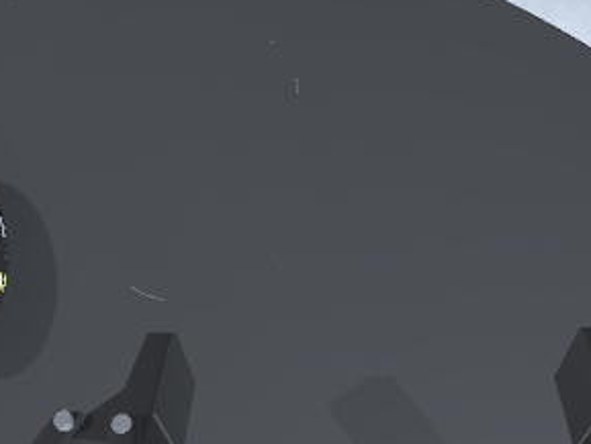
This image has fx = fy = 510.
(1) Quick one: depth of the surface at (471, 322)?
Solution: 0.161 m
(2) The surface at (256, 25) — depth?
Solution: 0.181 m
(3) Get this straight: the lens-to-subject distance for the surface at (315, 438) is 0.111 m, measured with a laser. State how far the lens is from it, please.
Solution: 0.111 m
